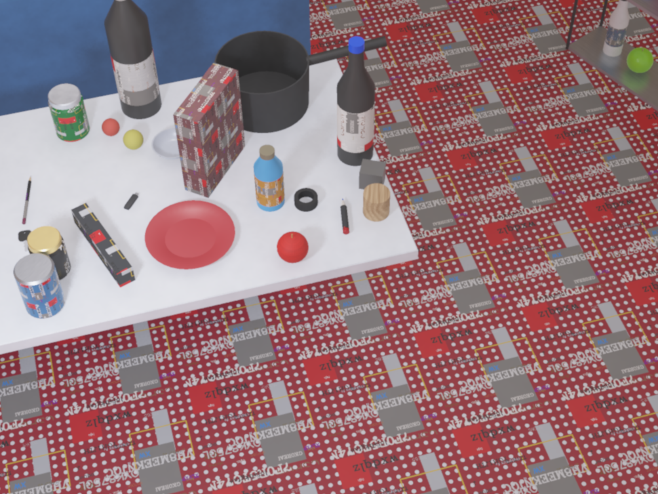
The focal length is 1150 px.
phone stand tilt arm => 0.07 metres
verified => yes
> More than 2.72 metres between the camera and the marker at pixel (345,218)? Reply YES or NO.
NO
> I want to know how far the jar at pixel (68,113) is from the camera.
2.36 metres
